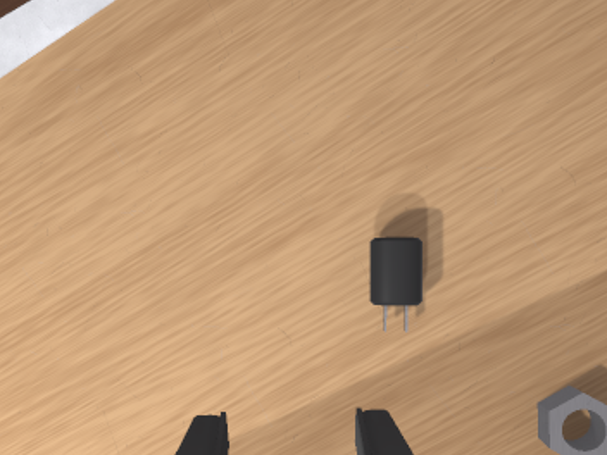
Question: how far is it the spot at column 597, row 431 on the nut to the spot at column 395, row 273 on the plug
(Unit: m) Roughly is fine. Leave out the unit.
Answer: 0.16

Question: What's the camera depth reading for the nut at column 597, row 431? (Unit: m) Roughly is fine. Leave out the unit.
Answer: 0.31

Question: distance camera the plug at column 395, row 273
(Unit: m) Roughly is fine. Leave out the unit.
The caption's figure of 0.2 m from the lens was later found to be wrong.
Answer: 0.32

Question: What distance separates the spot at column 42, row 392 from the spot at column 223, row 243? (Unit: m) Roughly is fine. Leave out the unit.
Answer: 0.17

